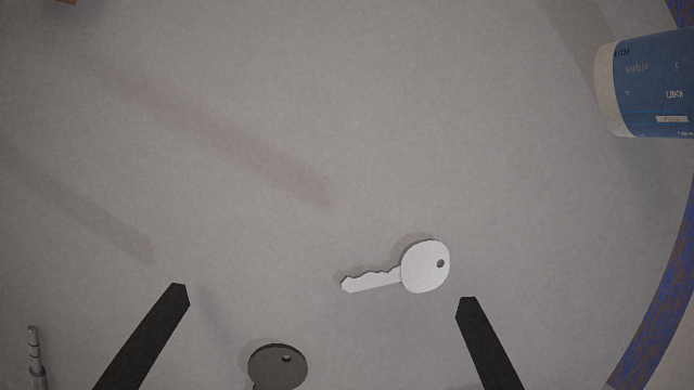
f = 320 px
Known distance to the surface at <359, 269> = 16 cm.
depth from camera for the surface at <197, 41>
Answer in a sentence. The camera is 12.8 cm from the surface at <197, 41>.
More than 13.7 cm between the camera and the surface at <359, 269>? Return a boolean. True
